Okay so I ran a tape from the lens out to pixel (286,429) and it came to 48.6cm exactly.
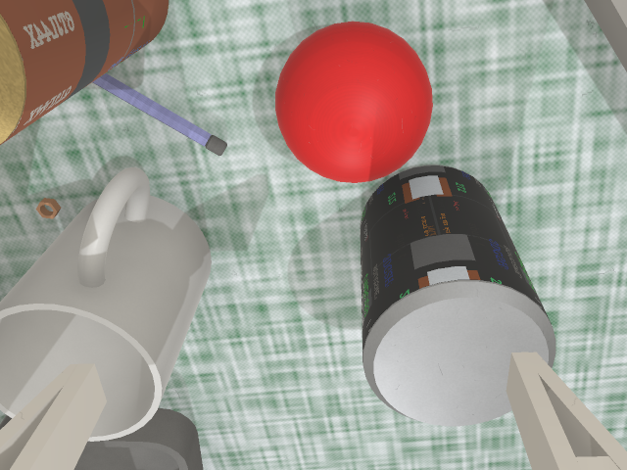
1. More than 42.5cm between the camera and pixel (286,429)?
Yep
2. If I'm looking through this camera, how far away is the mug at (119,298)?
29.2cm
